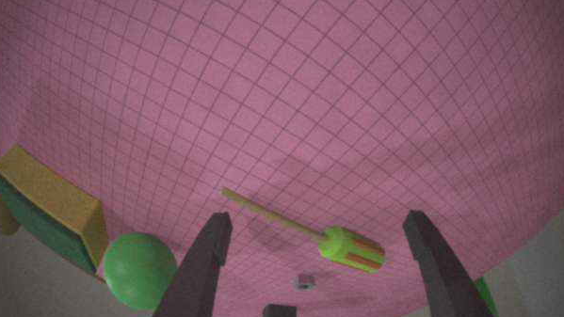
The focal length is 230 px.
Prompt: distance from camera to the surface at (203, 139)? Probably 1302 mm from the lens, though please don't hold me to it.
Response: 94 mm

